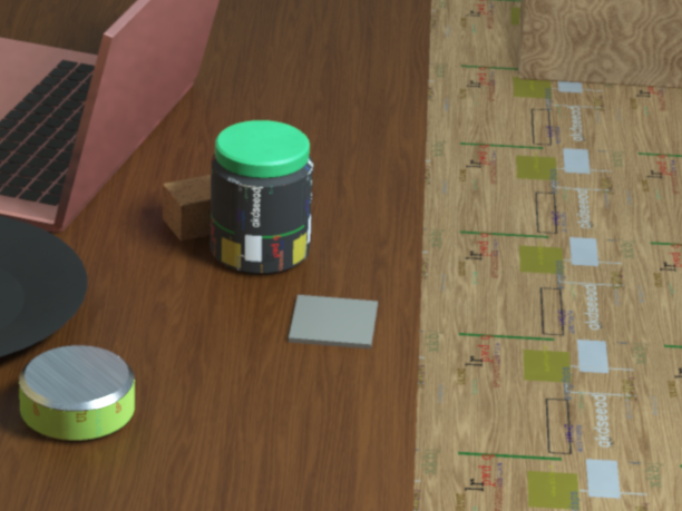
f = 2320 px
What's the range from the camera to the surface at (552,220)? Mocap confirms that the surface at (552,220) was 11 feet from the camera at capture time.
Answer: 11 feet
